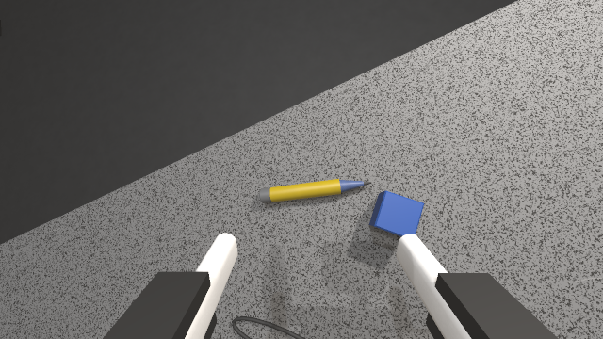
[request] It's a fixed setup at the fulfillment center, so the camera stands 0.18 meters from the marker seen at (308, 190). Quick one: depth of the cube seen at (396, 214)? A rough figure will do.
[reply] 0.15 meters.
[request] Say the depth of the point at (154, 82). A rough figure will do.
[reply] 0.86 meters.
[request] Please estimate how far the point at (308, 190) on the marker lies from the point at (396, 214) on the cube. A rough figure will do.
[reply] 0.07 meters.
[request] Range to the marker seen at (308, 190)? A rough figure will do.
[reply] 0.18 meters.
